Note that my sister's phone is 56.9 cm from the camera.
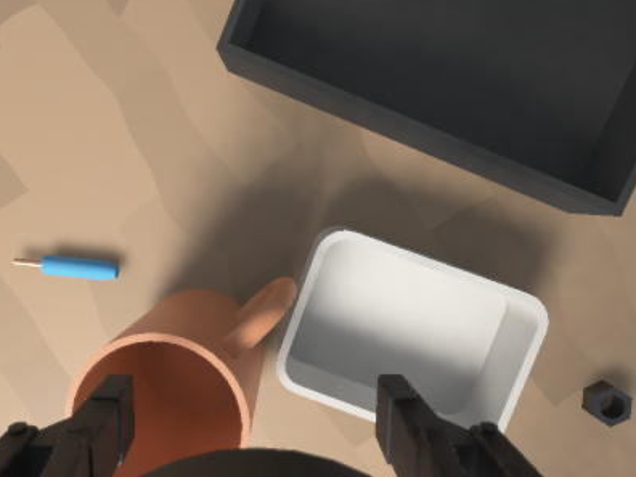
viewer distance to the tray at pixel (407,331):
27 cm
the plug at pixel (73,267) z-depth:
25 cm
